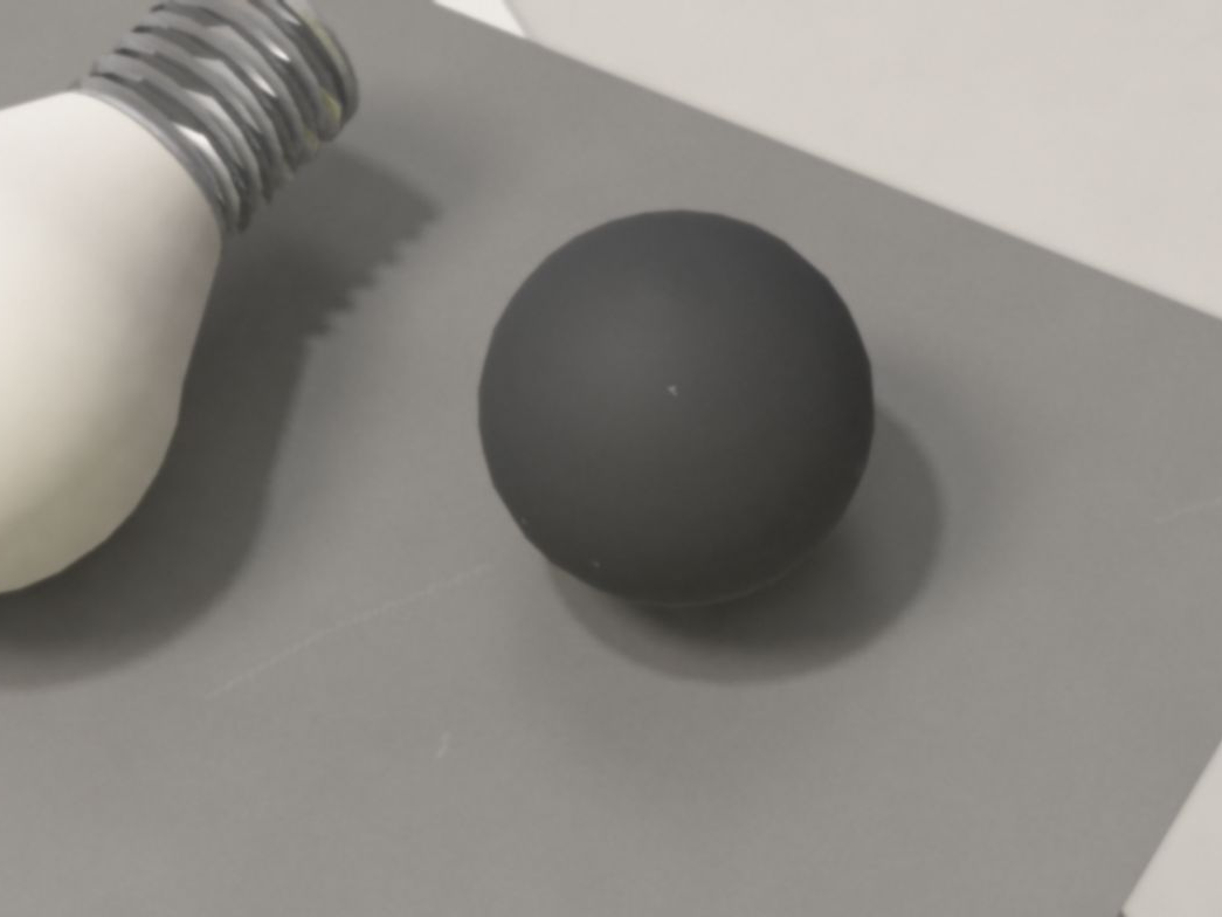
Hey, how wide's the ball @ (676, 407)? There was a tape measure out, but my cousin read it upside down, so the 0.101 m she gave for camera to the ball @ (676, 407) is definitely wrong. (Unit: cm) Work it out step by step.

Distance from the camera ≈ 43.6 cm
Endpoints: (478, 408), (874, 408)
Apparent span = 874 - 478 = 396 px
Focal length ≈ 4120 px
Real span = distance from the camera · apparent span / focal length = 43.6 · 396 / 4120 = 4.2 cm
